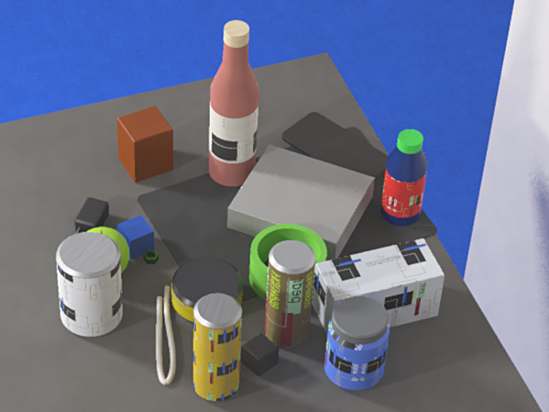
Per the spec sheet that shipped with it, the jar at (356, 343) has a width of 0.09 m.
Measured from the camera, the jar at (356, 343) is 2.57 m away.
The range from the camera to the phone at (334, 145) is 3 m.
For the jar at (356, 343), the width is 0.09 m.
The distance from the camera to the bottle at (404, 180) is 2.81 m.
